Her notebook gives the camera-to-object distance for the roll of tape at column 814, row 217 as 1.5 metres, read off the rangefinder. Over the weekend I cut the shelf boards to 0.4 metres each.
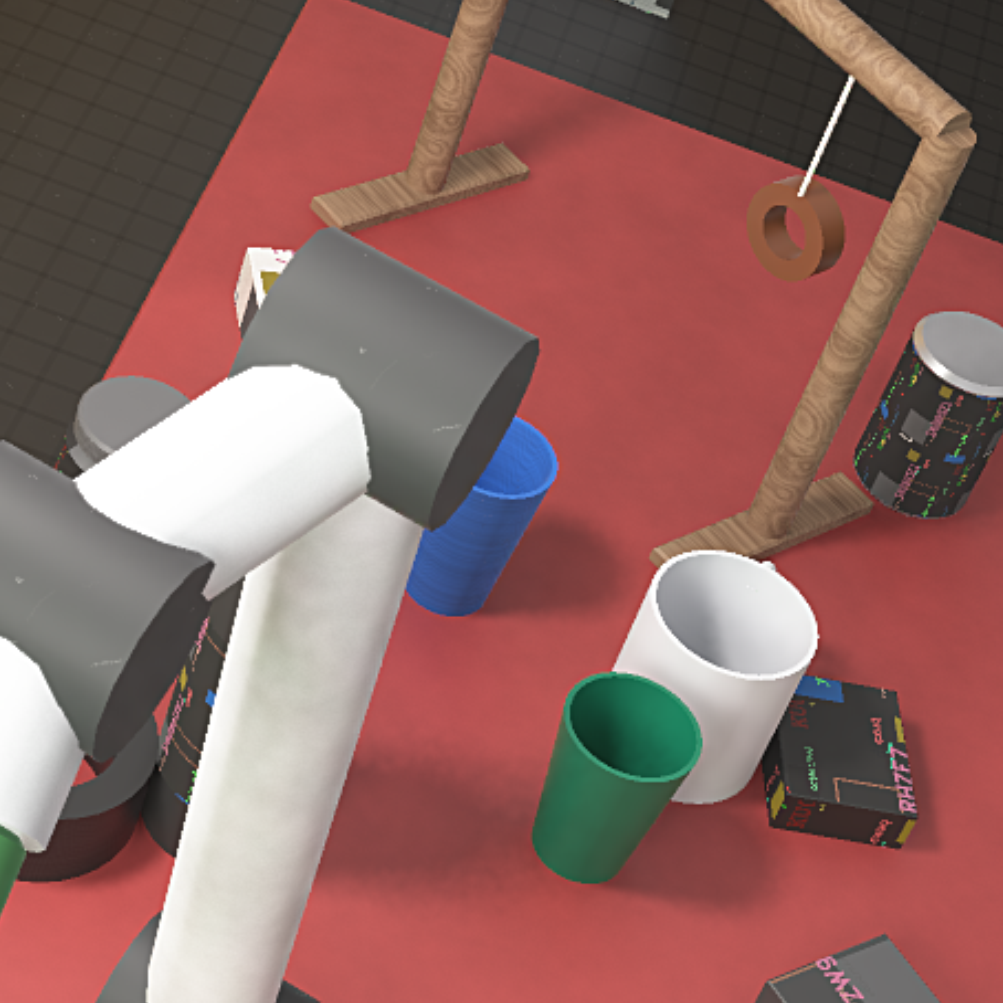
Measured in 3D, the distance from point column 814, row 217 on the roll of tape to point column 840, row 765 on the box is 0.3 metres.
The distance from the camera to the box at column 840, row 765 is 1.4 metres.
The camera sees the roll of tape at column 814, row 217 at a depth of 1.5 metres.
